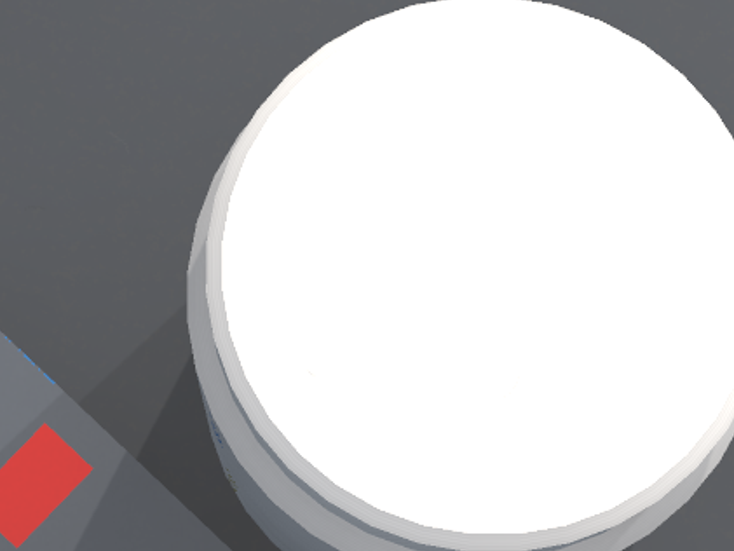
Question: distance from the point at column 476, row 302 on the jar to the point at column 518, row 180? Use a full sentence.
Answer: Taking depth into account, the point at column 476, row 302 on the jar and the point at column 518, row 180 are 0.6 inches apart.

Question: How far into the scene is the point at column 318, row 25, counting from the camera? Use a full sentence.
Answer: The distance between the lens and the point at column 318, row 25 is 15.1 inches.

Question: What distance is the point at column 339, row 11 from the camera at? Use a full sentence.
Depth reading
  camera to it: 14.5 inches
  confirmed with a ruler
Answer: Measured from the camera, the point at column 339, row 11 is 14.5 inches away.

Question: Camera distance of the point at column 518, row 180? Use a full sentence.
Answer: In camera coordinates, the point at column 518, row 180 has a depth of 10.6 inches.

